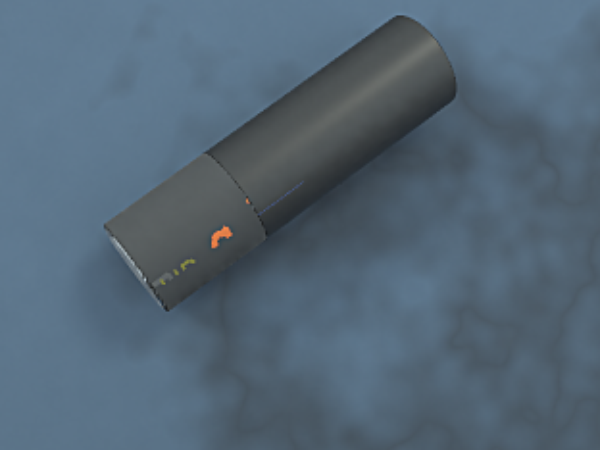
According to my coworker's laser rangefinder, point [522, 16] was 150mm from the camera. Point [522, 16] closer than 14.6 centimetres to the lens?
Nope.
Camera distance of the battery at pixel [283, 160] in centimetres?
12.5 centimetres.
